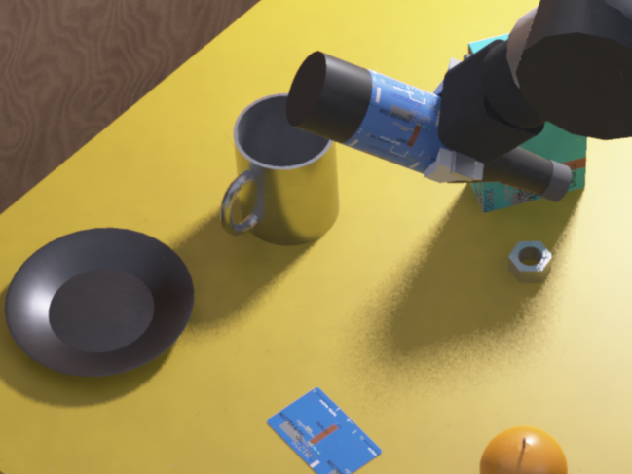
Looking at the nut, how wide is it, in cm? around 4 cm
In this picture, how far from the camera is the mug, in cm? around 244 cm
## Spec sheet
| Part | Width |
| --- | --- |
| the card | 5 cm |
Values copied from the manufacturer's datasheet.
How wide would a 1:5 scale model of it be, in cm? 1 cm
